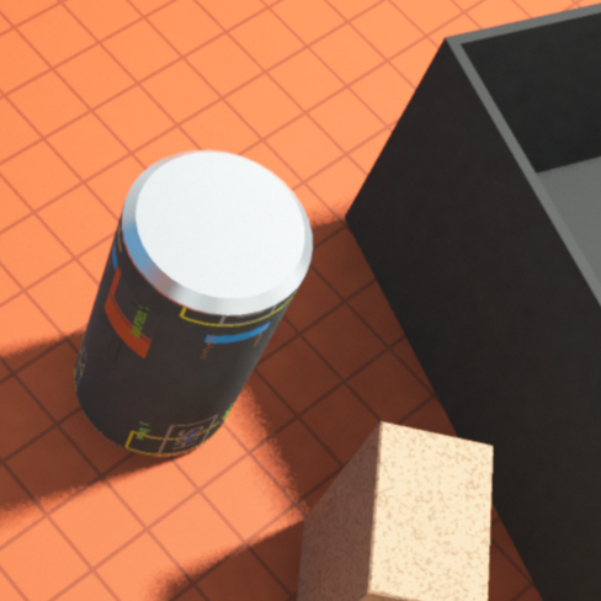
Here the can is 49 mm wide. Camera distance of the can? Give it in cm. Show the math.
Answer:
Real size ≈ 4.9 cm (from the question)
Opposite edges: (106, 264), (266, 343)
Size in pixels = √((266 − 106)² + (343 − 264)²) = 178 px
Focal length ≈ 1400 px
Depth = focal length × real size ÷ size in pixels = 1400 × 4.9 ÷ 178 = 38.5 cm
